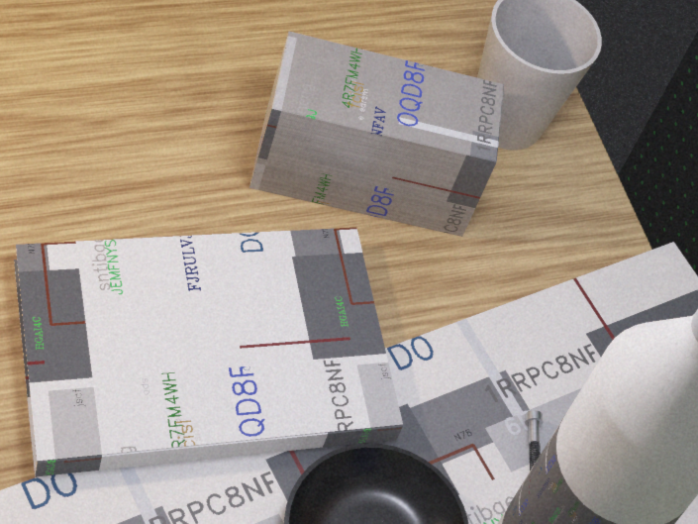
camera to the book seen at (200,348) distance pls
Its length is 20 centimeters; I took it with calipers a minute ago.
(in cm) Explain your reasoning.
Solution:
Physical span ~ 20.0 cm (given)
Opposite edges: (24, 360), (379, 325)
Span in pixels = sqrt((379 - 24)**2 + (360 - 325)**2) = 357 px
Focal length ~ 1680 px
Distance = focal length * physical span / span in pixels = 1680 * 20.0 / 357 = 94.1 cm
